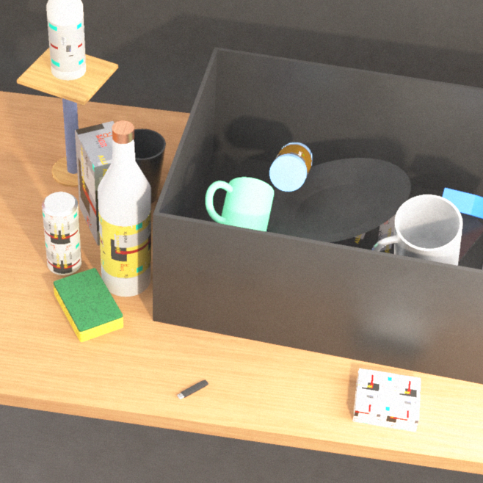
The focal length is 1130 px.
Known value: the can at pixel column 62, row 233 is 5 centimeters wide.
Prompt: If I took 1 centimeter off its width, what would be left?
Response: 4 centimeters

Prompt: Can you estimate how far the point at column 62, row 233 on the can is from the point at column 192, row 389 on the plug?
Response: 30 centimeters

